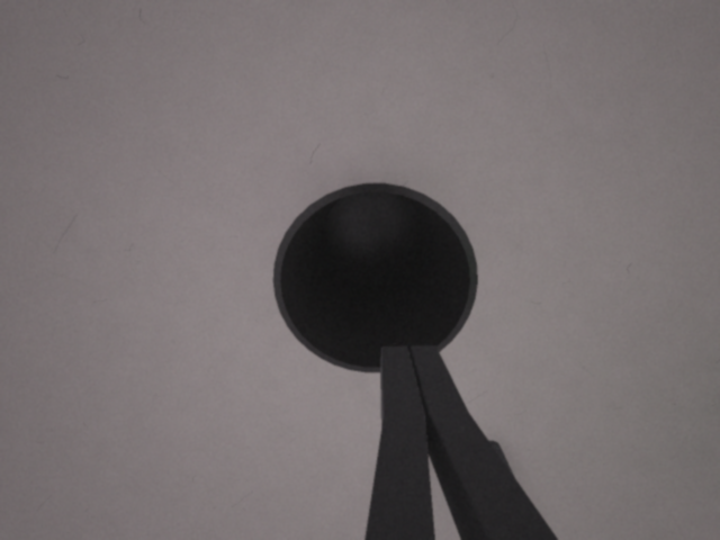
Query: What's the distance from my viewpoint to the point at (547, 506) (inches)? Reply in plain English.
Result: Its depth is about 11.3 in.
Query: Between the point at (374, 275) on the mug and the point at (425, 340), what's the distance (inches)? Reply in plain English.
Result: The distance is about 3.6 in.
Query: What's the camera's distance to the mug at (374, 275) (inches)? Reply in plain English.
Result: Somewhere near 8 in.
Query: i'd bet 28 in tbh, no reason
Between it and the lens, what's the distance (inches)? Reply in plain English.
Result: Roughly 8 in from the viewpoint.
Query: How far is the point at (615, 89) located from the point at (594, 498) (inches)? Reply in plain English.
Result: Just about 15.5 in.
